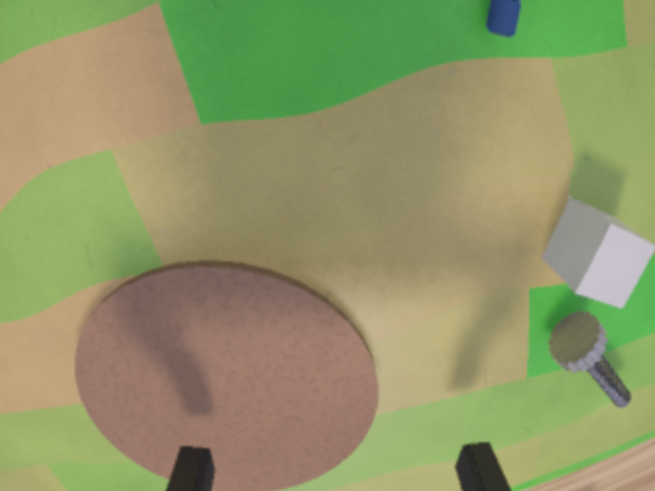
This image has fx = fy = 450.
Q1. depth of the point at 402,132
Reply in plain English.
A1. Somewhere near 4.2 in.

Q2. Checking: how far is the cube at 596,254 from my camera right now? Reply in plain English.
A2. It's 4 in away.

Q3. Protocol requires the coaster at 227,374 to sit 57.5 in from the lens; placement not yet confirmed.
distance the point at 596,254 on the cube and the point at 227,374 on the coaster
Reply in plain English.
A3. Just about 4.3 in.

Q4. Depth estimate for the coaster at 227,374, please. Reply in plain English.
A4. Close to 5 in.

